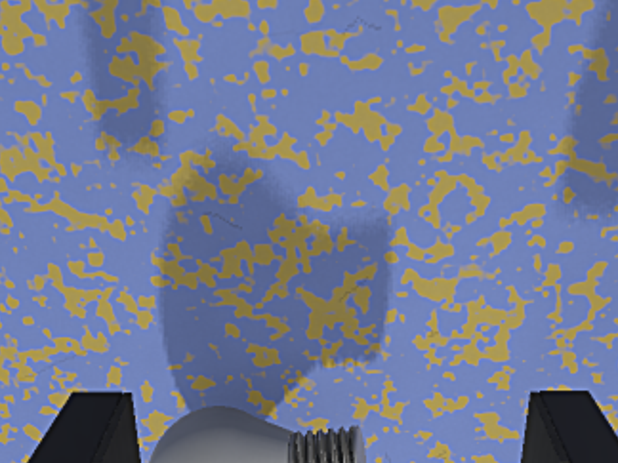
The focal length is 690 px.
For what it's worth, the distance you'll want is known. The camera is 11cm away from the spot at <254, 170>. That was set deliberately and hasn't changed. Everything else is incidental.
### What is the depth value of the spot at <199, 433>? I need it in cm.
11.6 cm.

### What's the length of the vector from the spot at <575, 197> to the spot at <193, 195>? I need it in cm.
It comes to 6.1 cm.

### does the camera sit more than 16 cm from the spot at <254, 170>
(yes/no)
no

